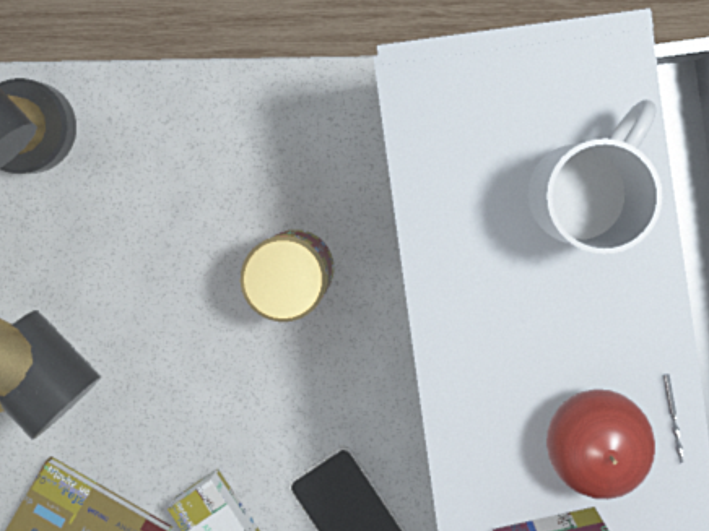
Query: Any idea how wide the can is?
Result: ~3 inches
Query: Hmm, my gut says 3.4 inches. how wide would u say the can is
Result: ~3 inches
